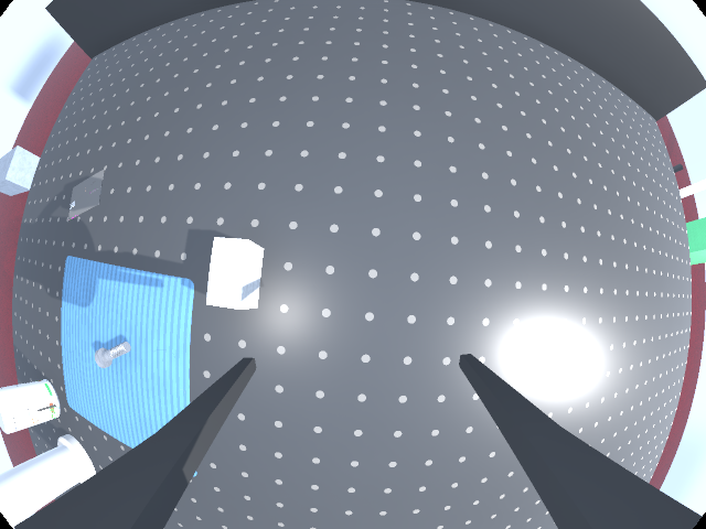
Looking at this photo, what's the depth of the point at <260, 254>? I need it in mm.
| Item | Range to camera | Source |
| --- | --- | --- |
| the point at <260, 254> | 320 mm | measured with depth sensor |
320 mm
